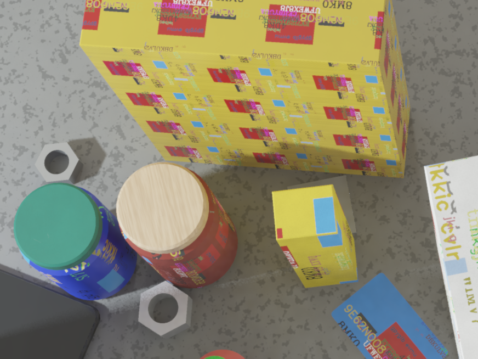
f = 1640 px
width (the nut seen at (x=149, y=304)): 0.047 meters
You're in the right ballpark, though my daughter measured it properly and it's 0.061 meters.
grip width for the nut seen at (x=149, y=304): 0.061 meters
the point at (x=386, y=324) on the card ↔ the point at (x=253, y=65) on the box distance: 0.406 meters
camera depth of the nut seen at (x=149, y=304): 1.704 meters
